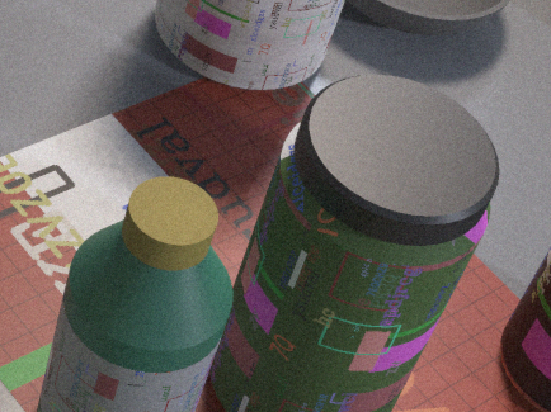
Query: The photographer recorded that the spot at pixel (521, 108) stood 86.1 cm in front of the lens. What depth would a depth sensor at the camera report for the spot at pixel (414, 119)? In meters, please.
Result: 0.596m
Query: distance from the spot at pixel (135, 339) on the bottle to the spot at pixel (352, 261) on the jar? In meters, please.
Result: 0.083m
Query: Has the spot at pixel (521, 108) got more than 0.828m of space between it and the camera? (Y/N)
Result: Y
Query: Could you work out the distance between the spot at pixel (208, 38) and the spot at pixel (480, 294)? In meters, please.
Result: 0.185m
